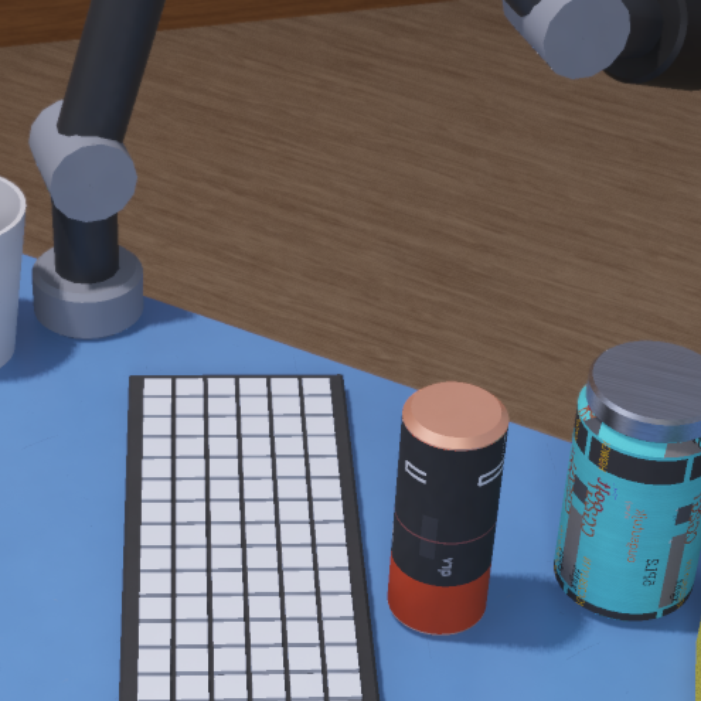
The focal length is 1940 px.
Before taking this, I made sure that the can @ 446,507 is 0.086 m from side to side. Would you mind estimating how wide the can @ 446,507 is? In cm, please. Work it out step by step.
Real size ≈ 8.6 cm, as given
No estimate is needed, so the answer is 8.6 cm.
